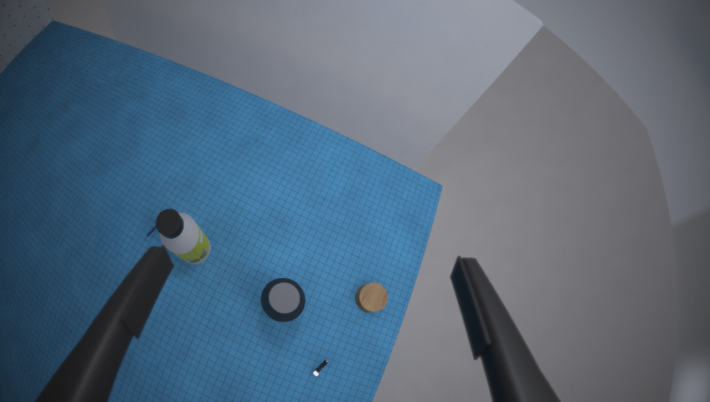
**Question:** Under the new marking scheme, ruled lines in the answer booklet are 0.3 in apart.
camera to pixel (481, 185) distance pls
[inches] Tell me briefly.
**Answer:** Measured from the camera, pixel (481, 185) is 62.5 in away.

